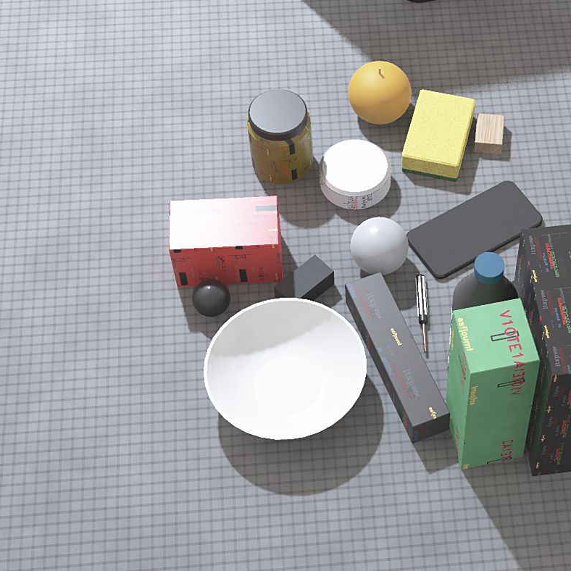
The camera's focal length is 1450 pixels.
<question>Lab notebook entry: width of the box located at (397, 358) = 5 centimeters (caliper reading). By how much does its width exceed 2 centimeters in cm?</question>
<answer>3 centimeters</answer>
